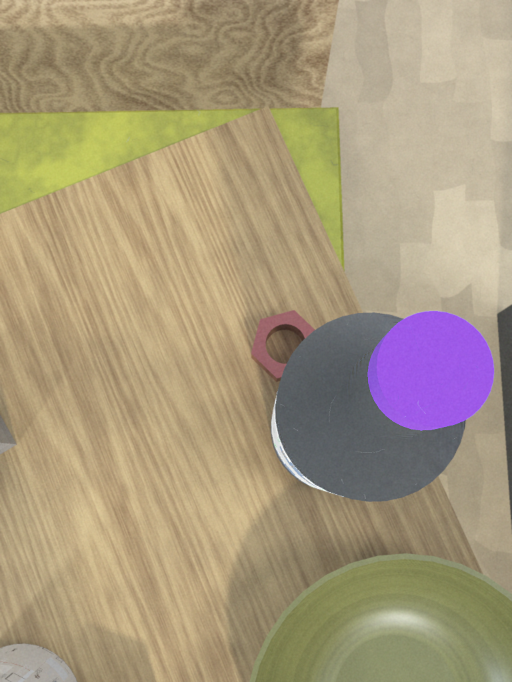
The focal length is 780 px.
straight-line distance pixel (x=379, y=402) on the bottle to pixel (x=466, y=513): 1.135 m
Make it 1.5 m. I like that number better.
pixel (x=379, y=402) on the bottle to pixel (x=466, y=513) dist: 1.135 m
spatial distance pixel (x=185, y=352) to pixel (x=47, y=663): 0.201 m
